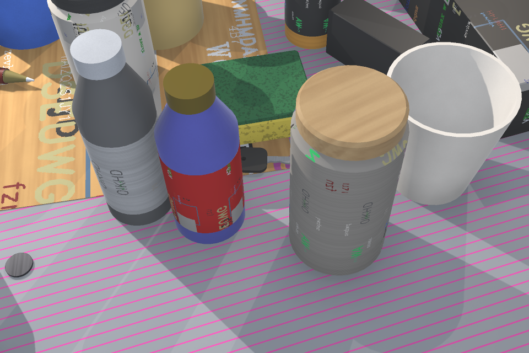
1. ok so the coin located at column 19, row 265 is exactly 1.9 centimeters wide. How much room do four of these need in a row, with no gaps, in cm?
Going by the figure you gave, it's 7.6 centimeters.
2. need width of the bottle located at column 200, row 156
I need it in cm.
5.1 centimeters wide.
